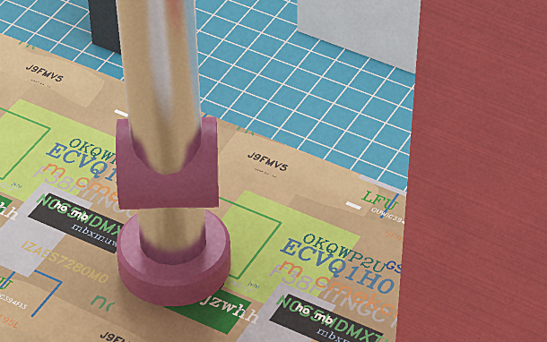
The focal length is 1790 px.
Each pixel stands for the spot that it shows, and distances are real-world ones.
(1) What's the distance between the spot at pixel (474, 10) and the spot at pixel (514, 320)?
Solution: 24.2 centimeters.
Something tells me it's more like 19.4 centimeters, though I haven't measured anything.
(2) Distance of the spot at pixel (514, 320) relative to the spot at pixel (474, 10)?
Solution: 24.2 centimeters.
